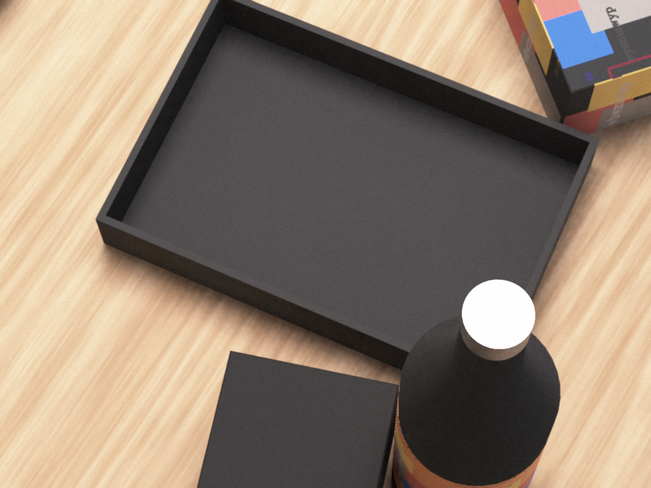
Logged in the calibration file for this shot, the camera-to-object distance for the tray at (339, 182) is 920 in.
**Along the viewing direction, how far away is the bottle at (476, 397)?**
about 32.7 in

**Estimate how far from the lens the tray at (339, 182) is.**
920 in can't be right. It looks like about 43.9 in.

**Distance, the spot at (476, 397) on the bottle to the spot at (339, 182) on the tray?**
about 12.2 in

